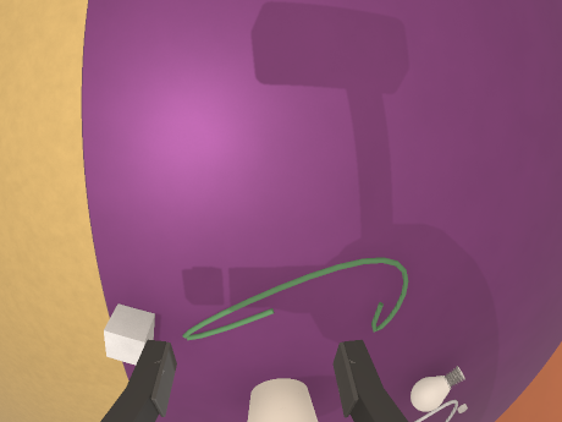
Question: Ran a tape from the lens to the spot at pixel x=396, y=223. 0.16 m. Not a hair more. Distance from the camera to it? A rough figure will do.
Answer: 0.16 m

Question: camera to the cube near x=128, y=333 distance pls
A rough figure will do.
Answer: 0.14 m

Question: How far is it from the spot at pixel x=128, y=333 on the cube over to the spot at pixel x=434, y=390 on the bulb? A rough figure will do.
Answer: 0.25 m

